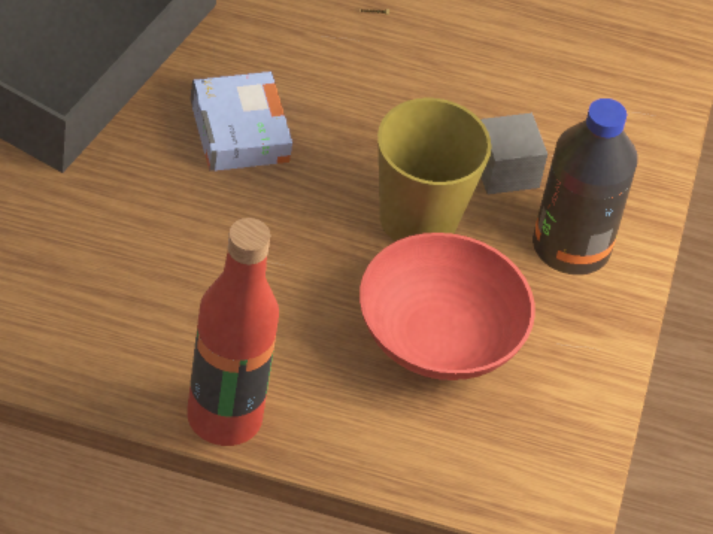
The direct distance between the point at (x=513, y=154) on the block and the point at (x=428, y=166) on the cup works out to 0.07 m.
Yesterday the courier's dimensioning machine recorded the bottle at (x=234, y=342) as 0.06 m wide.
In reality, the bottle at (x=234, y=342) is 0.06 m wide.
